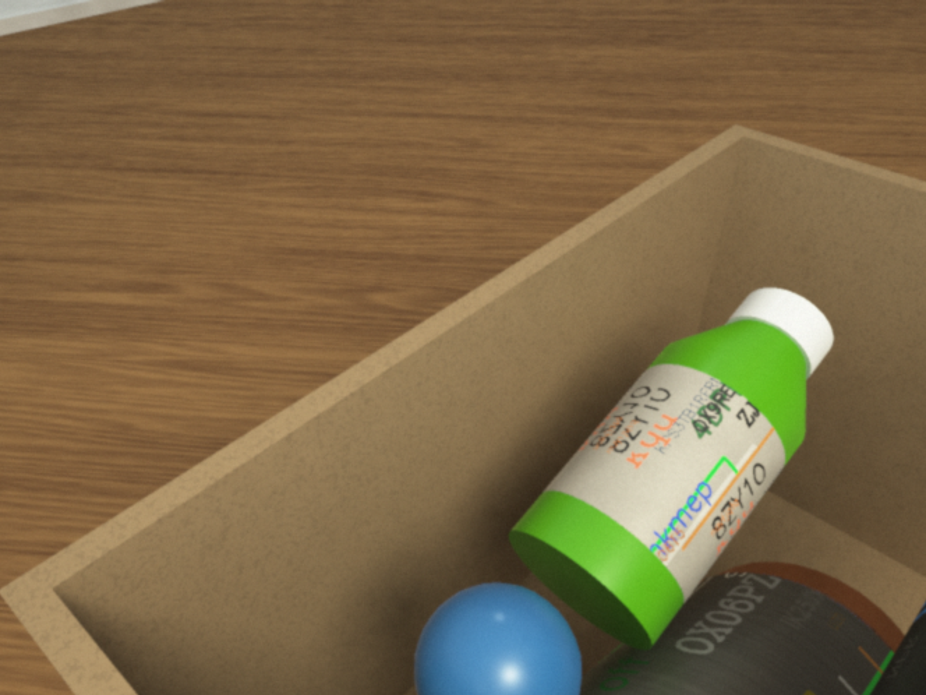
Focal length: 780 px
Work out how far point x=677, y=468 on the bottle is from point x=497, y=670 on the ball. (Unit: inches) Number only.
2.9
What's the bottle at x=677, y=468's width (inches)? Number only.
1.8
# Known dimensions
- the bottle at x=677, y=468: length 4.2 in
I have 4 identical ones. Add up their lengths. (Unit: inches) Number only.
16.8
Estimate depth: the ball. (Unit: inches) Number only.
6.1
